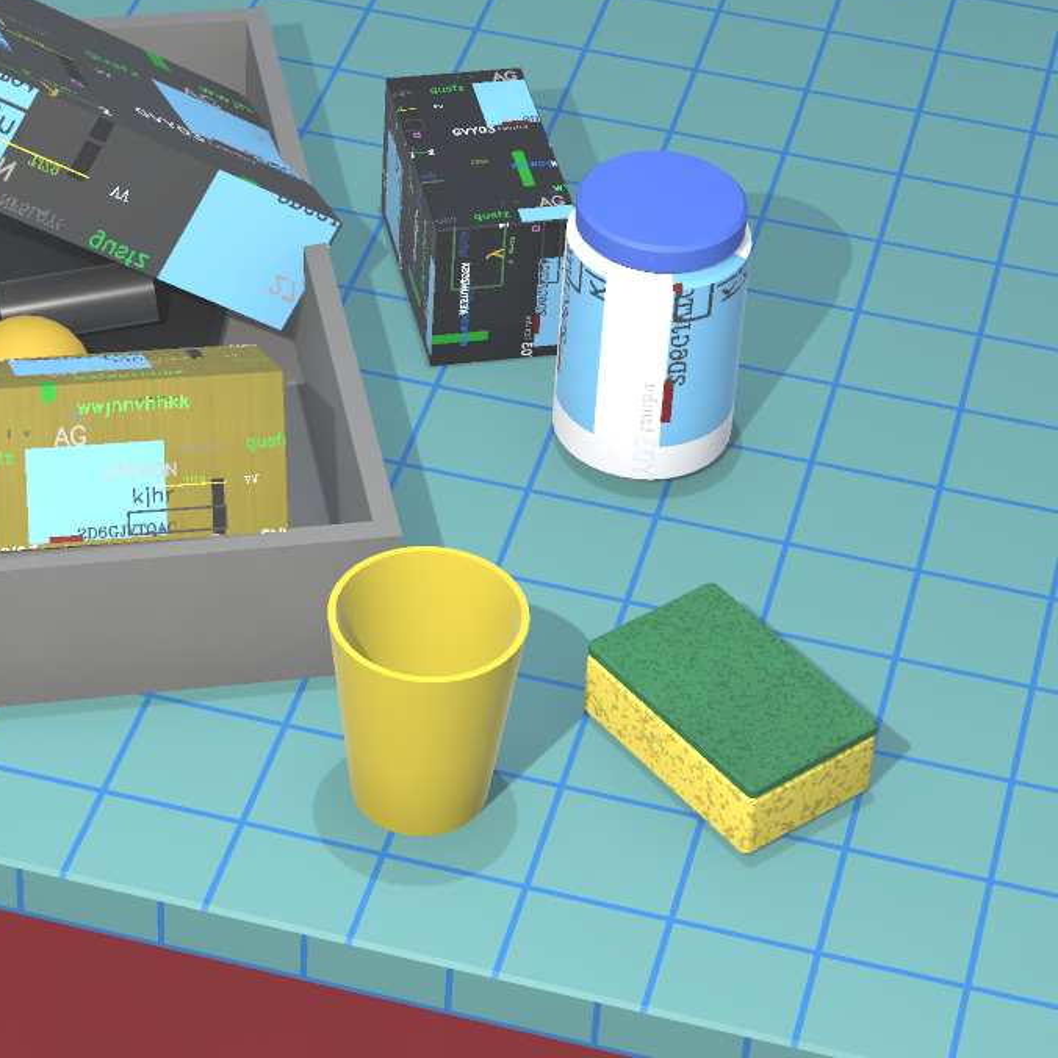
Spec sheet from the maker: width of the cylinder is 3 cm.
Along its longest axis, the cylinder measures 7 cm.
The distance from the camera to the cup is 162 cm.
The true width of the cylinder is 3 cm.
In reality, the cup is 7 cm wide.
